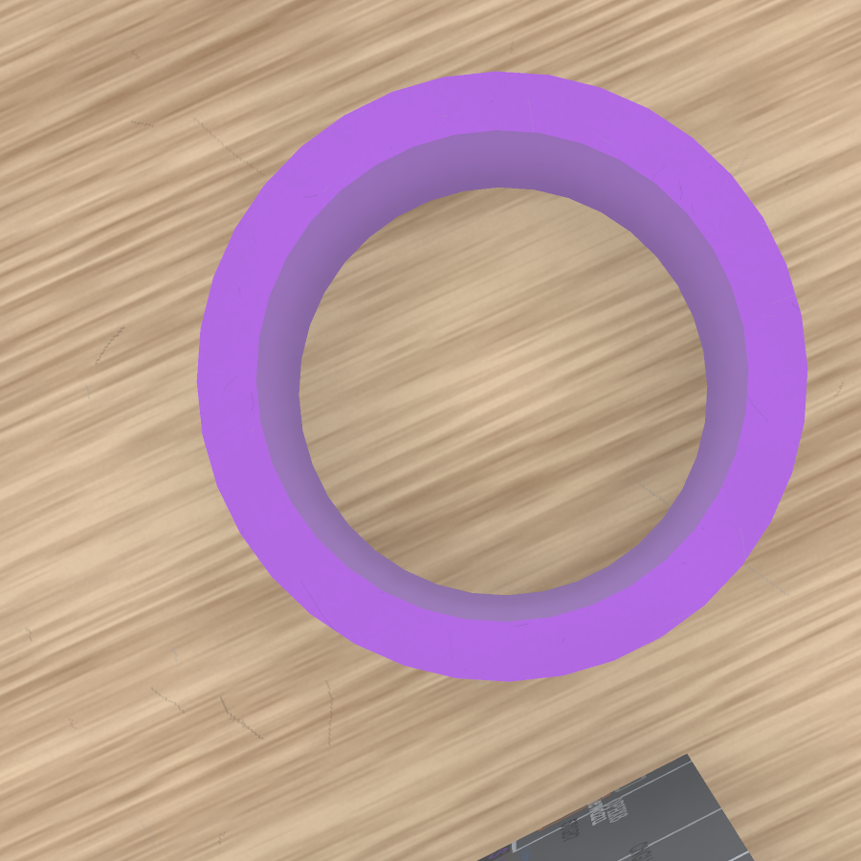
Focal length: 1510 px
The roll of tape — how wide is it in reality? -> ~9.4 cm.
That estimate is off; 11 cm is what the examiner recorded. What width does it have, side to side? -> 11 cm.
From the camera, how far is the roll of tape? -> ~29.2 cm.
